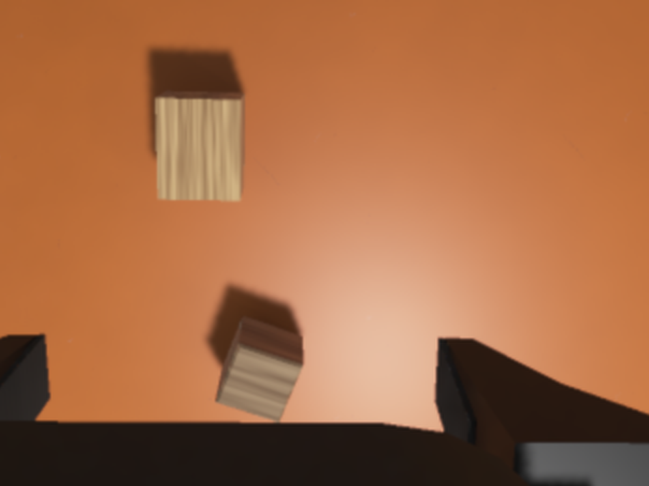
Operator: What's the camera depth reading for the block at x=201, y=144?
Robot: 0.318m
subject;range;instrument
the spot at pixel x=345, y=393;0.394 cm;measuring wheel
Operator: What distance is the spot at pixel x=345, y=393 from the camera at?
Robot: That 0.394 cm doesn't fit this picture. I'd estimate 0.394m.
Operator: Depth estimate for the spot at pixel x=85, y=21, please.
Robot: 0.325m
